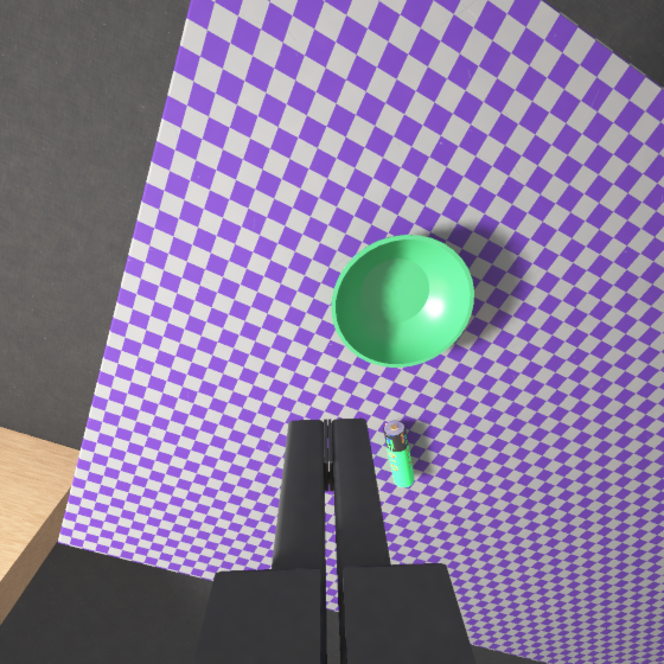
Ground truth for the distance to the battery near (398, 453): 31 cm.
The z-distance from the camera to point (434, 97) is 21 cm.
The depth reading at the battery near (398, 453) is 31 cm.
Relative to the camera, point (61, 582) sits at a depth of 143 cm.
